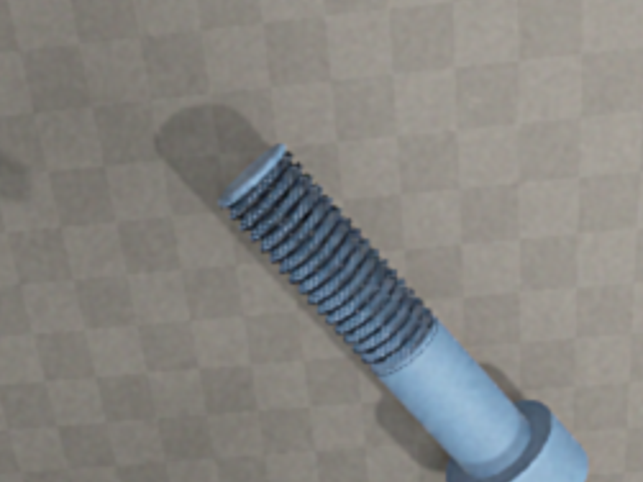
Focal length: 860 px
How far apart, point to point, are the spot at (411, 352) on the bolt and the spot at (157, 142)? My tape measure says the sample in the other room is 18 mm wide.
Estimated: 60 mm.
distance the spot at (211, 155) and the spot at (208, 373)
About 45 mm apart.
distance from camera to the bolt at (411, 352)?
Its depth is about 150 mm.
